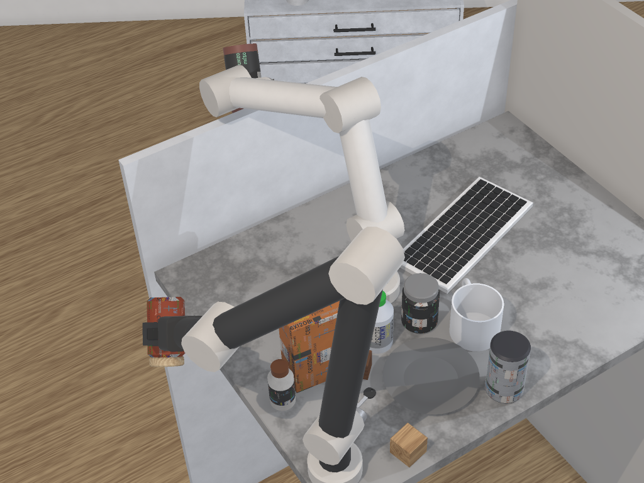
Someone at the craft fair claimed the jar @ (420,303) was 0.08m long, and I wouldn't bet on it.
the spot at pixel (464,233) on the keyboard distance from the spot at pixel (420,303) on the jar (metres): 0.27
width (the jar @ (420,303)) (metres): 0.06
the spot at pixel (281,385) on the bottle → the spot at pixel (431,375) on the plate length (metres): 0.27
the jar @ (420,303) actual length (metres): 0.11
